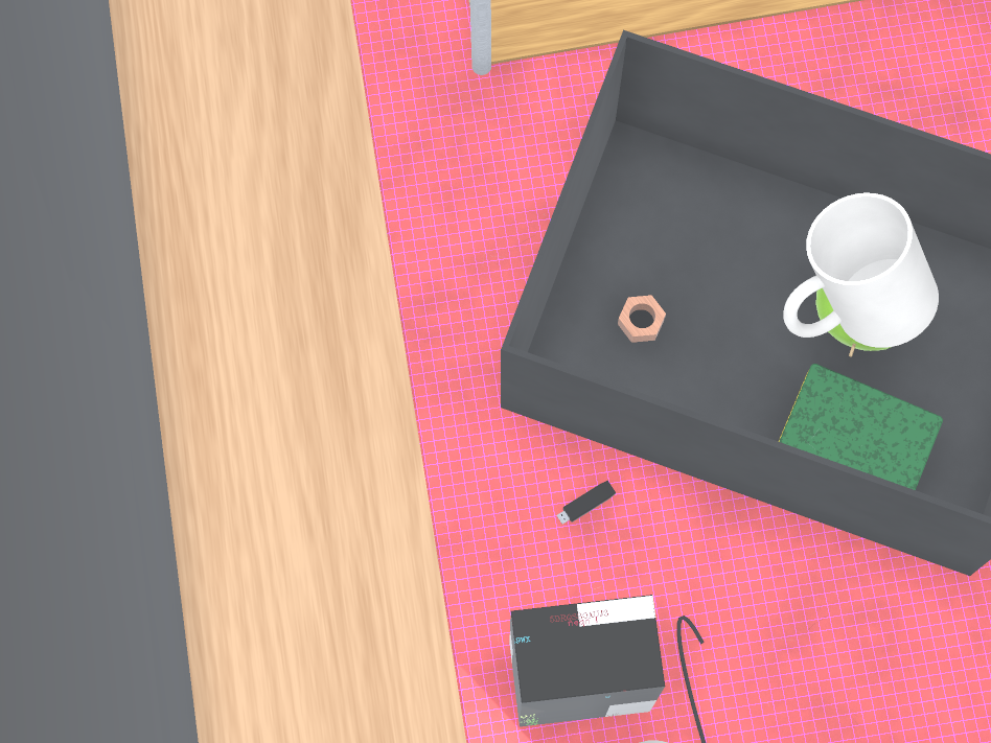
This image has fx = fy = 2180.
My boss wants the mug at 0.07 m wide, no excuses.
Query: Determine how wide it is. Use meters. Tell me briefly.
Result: Width-wise, the mug comes in at 0.09 m.
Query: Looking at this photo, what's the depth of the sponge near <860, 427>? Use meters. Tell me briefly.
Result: The z-distance from the camera to the sponge near <860, 427> is 1.66 m.
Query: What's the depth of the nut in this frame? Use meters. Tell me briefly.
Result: The z-distance from the camera to the nut is 1.71 m.
